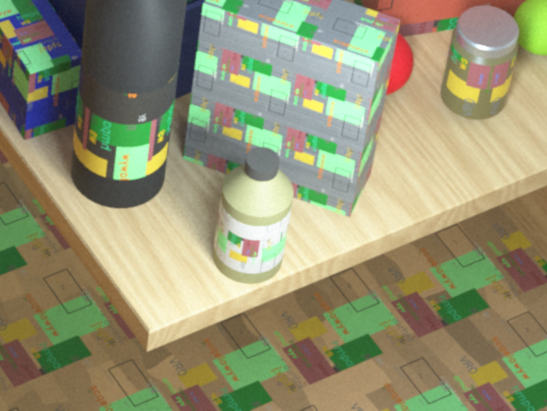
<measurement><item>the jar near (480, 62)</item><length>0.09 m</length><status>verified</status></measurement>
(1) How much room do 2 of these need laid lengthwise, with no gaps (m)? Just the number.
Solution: 0.18
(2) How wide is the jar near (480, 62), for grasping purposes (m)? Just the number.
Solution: 0.05
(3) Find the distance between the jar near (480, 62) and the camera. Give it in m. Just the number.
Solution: 2.54
